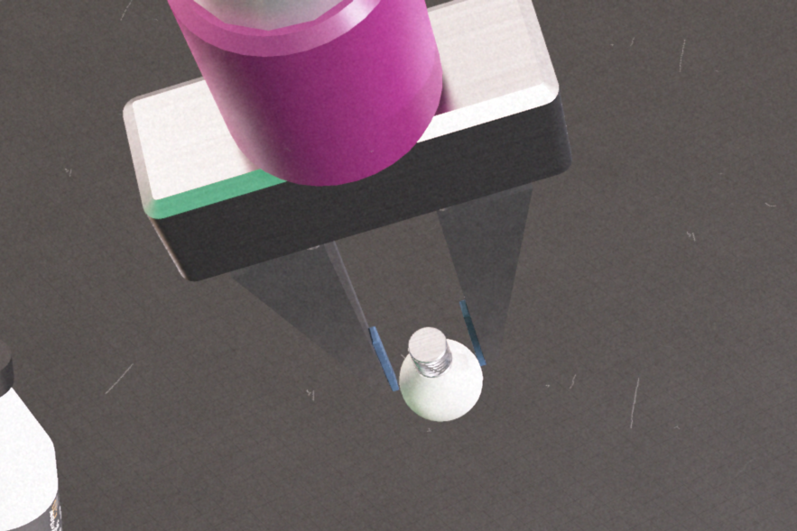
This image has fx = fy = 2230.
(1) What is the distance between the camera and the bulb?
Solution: Approx. 66 cm.
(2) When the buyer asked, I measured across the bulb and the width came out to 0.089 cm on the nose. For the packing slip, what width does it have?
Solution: About 2.5 cm, going by the photo. Is 0.089 cm a typo?
